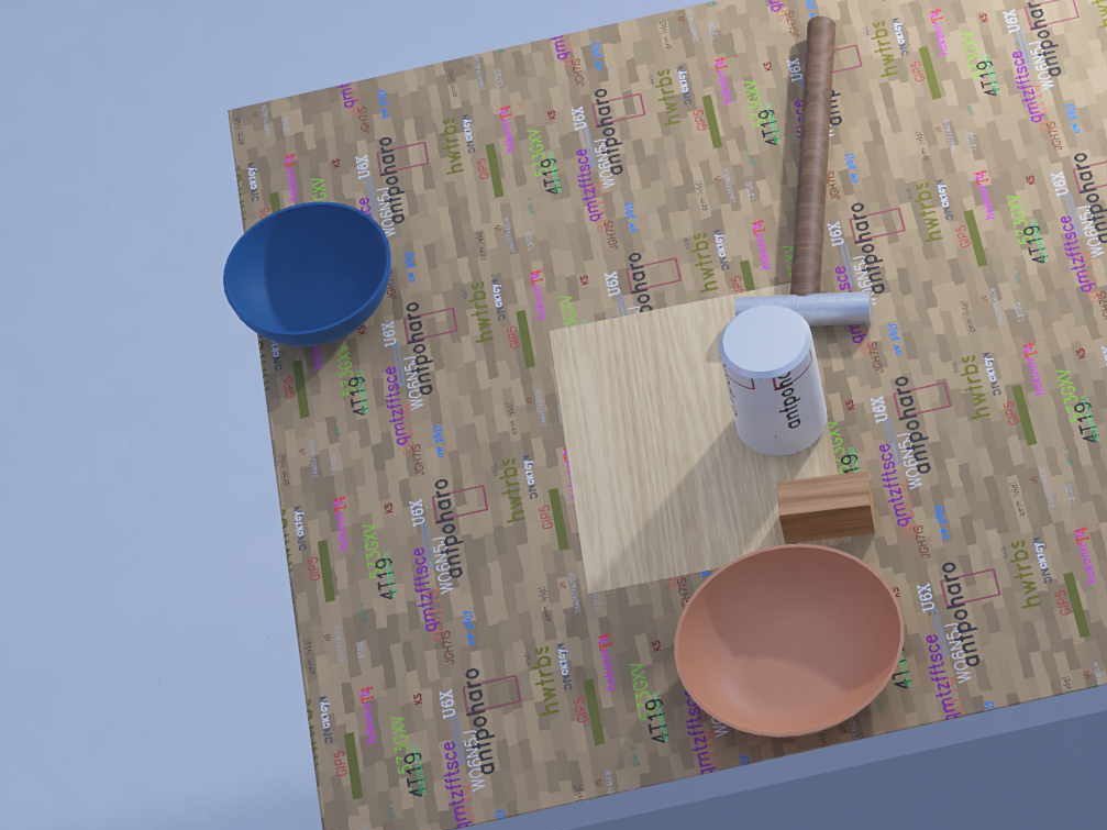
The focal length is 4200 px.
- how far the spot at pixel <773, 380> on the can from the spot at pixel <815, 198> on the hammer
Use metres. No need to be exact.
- 0.3m
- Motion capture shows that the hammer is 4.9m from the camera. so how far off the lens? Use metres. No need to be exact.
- 4.9m
